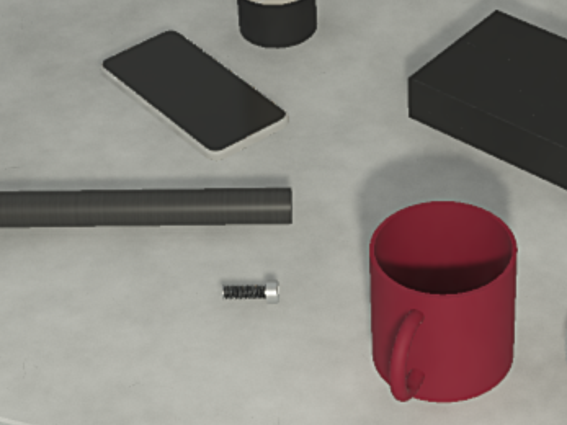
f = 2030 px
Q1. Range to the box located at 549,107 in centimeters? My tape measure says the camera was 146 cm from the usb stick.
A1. 140.1 cm.

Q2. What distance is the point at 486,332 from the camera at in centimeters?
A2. 121 cm.

